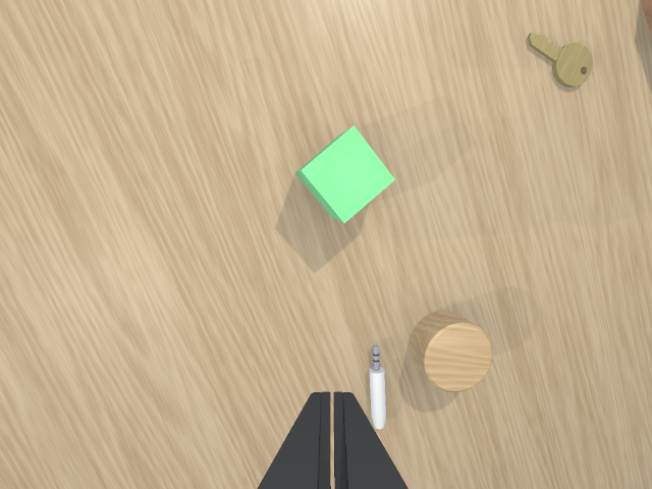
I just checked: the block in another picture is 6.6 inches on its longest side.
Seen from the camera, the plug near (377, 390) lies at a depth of 8.2 inches.
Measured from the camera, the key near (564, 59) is 8 inches away.
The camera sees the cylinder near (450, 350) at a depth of 7.7 inches.
